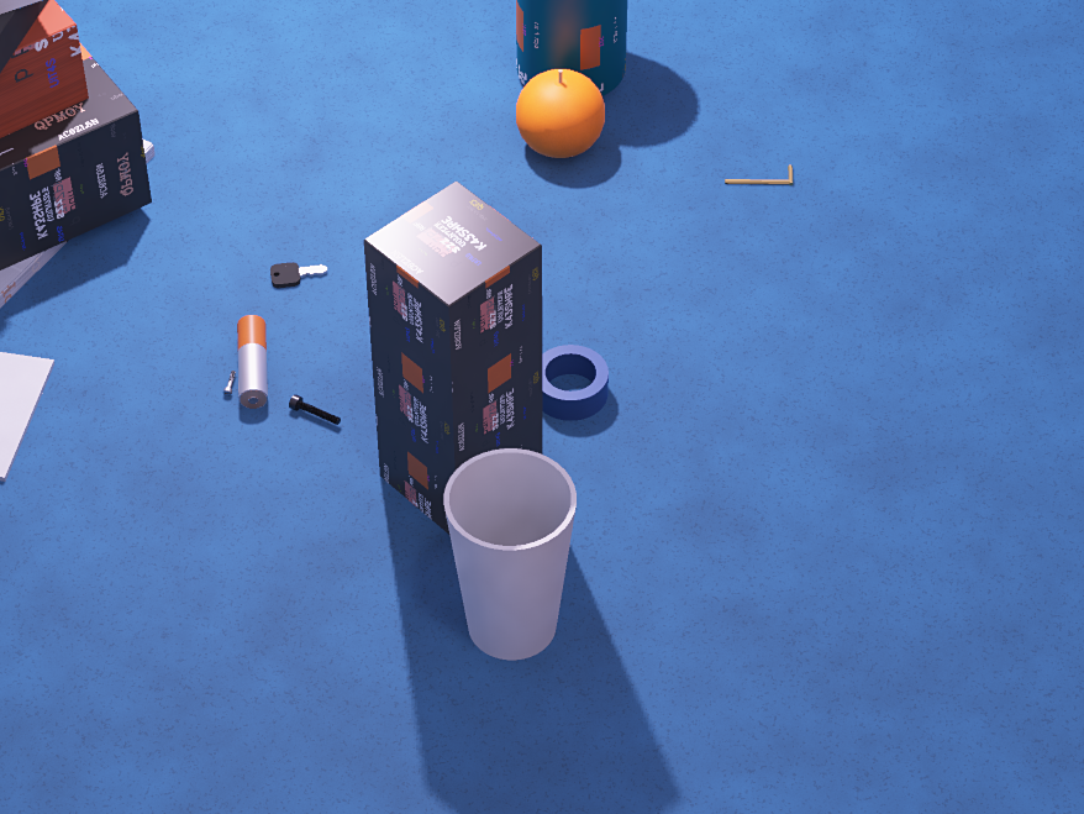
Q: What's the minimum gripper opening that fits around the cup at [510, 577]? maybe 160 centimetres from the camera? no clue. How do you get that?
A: Distance ≈ 156.9 cm
Edges: (455, 564), (569, 542)
Apparent size = sqrt((569 - 455)^2 + (564 - 542)^2) = 116 px
Focal length ≈ 2820 px
Actual size = distance * apparent size / focal length = 156.9 * 116 / 2820 = 6.5 cm
